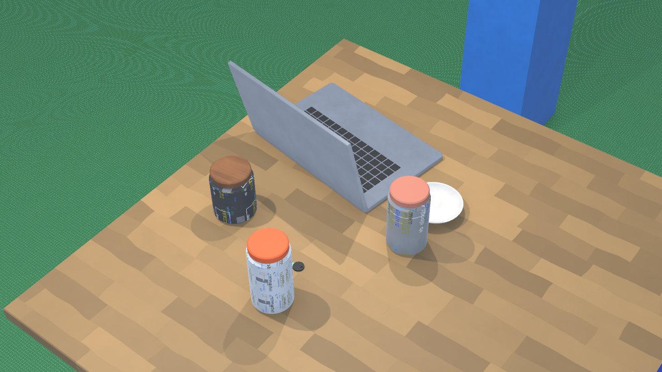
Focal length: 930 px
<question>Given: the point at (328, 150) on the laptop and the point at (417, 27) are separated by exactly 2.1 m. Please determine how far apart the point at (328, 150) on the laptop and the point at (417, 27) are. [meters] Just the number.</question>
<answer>2.1</answer>
